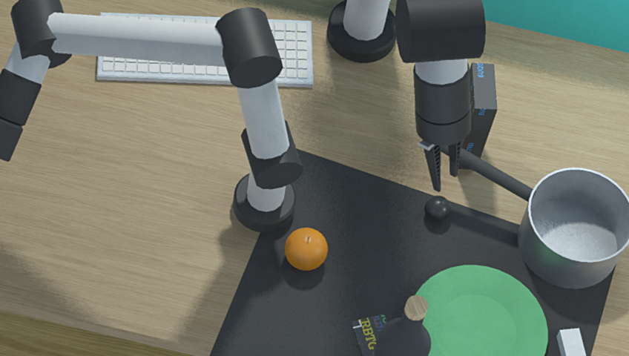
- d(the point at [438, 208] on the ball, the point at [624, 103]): 0.42 metres
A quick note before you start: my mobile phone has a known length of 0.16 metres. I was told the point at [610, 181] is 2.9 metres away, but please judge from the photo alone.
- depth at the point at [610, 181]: 2.69 metres
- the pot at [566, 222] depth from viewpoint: 2.75 metres
